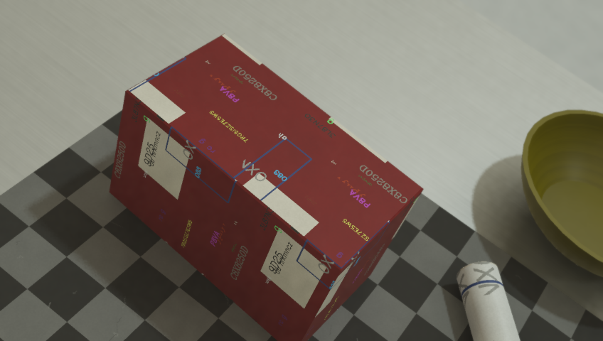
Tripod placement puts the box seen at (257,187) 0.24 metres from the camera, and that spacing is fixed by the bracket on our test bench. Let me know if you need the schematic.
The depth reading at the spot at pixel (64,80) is 0.32 metres.
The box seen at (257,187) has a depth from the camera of 0.24 metres.
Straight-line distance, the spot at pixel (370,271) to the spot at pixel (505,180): 0.09 metres.
